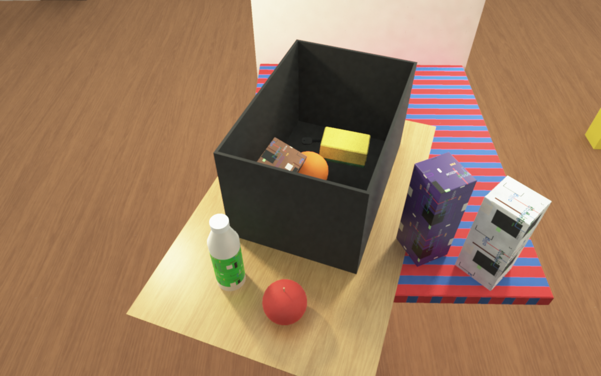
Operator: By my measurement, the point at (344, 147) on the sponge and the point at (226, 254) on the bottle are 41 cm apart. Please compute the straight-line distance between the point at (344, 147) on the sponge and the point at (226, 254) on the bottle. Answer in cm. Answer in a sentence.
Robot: It comes to 41 cm.
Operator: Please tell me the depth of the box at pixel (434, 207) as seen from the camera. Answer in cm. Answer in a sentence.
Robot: The depth is 95 cm.
